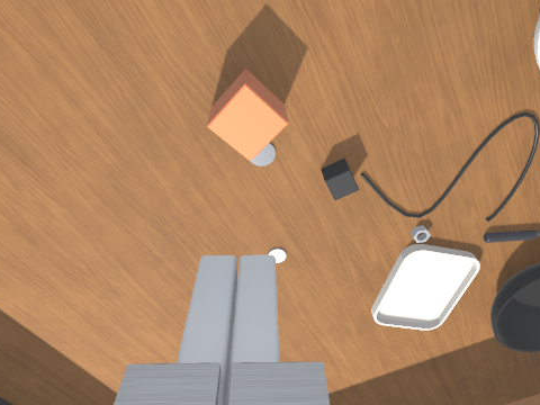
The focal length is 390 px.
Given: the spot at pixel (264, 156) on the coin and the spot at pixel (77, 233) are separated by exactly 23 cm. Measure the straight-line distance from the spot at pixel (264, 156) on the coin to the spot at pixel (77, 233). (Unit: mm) 230
